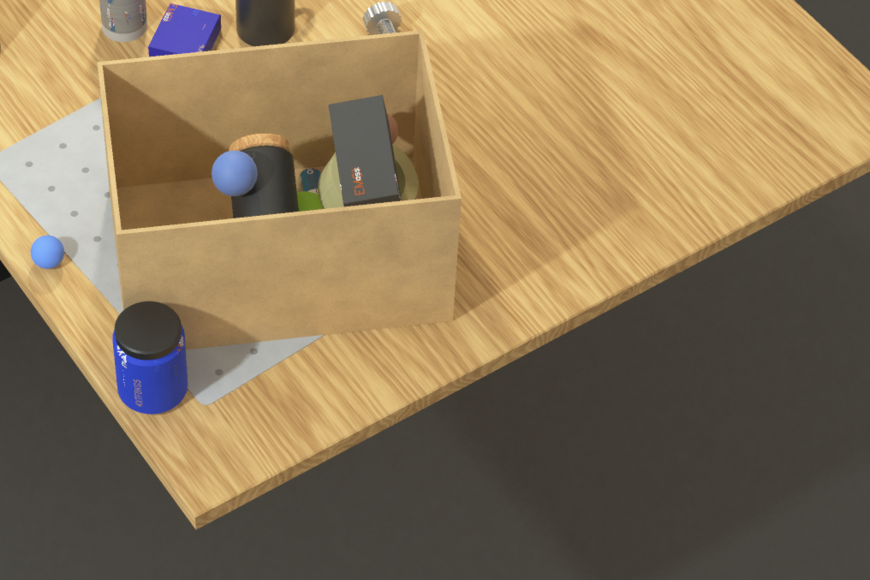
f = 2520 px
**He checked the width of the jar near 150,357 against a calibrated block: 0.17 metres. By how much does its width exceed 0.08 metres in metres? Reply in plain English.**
It works out to 0.09 metres.

